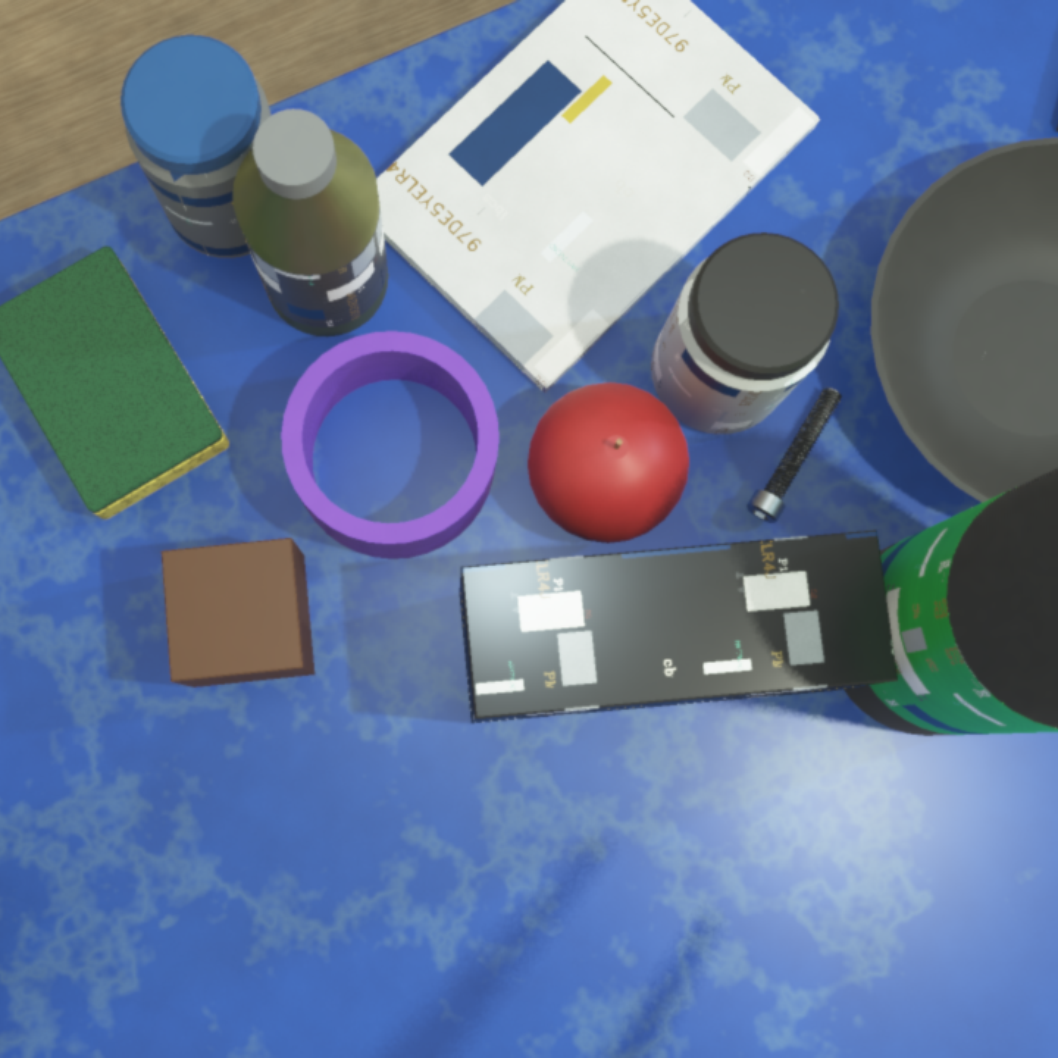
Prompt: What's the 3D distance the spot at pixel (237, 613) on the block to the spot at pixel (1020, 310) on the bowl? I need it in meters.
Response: 0.388 metres

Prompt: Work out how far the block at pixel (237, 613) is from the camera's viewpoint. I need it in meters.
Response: 0.581 metres

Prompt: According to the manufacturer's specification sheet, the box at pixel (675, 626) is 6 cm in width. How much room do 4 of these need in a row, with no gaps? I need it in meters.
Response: 0.24 metres

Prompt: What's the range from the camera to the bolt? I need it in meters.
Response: 0.639 metres

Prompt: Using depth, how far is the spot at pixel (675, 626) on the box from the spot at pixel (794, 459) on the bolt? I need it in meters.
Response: 0.138 metres

